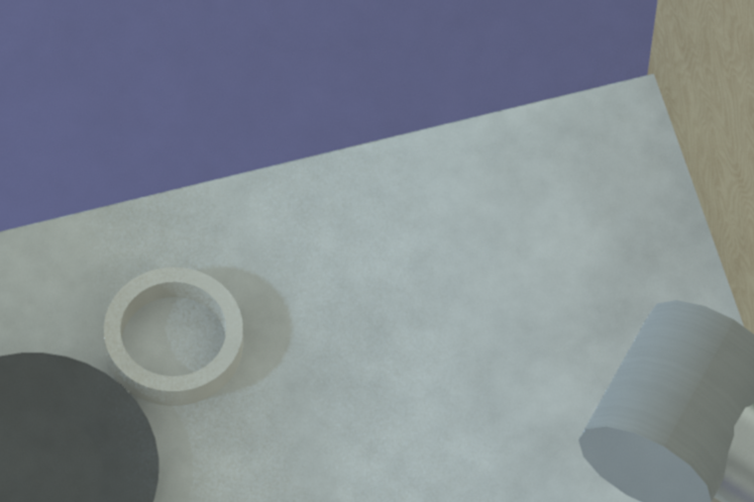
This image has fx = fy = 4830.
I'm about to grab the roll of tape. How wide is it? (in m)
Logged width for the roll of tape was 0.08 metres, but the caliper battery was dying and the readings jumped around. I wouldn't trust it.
0.1
